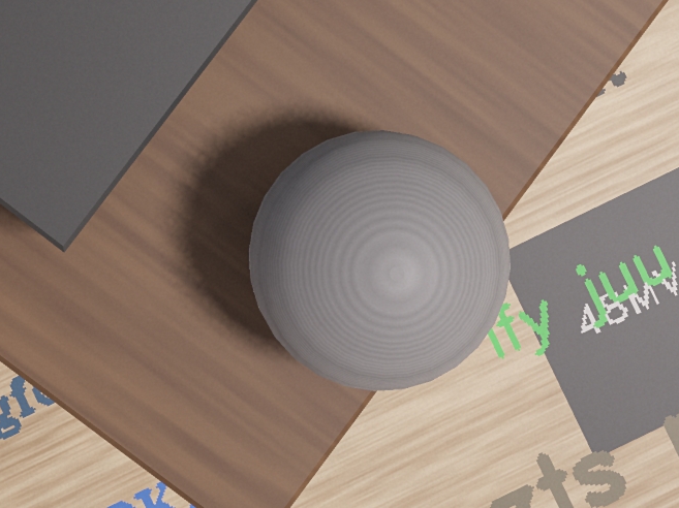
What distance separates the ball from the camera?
27.6 cm
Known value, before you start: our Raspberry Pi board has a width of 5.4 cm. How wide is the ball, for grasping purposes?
3.9 cm
